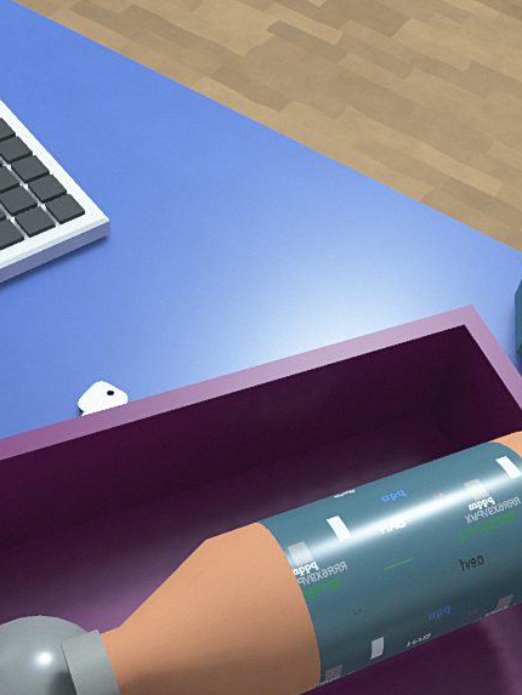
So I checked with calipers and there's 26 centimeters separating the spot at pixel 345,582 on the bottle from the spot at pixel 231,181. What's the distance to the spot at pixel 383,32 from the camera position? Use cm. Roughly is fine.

162 centimeters.

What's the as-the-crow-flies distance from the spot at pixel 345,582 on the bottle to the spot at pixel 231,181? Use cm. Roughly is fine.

26 centimeters.

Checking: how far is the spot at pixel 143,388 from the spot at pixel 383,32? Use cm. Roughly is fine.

138 centimeters.

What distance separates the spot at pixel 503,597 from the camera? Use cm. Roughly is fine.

27 centimeters.

